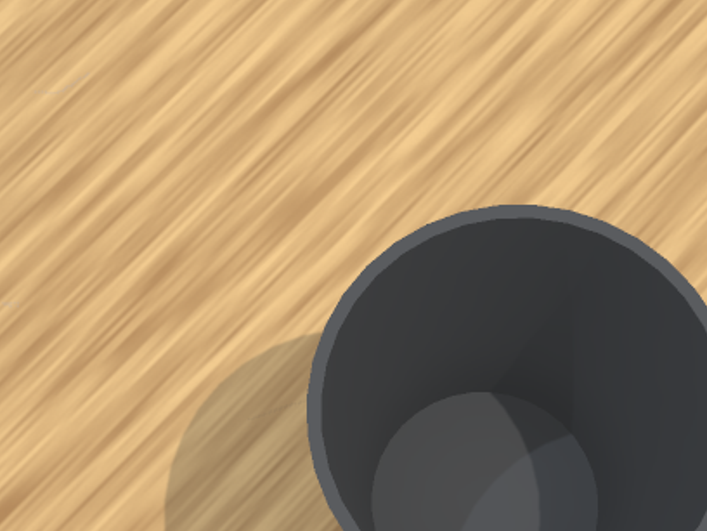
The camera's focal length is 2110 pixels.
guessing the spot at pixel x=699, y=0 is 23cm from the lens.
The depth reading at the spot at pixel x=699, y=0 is 58.1cm.
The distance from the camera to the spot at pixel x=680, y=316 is 45.3cm.
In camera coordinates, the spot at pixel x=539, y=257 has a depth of 46.8cm.
